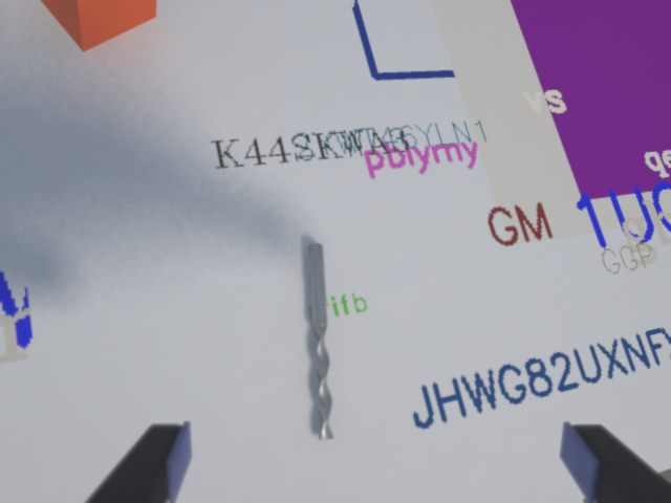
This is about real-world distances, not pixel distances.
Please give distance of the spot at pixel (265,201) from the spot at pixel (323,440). About 7.4 cm.
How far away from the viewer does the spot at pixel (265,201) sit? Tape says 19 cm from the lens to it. 19 cm.
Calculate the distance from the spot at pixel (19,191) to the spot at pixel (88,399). About 6 cm.
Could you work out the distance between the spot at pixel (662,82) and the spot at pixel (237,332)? About 21.1 cm.
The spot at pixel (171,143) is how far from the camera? About 18.7 cm.
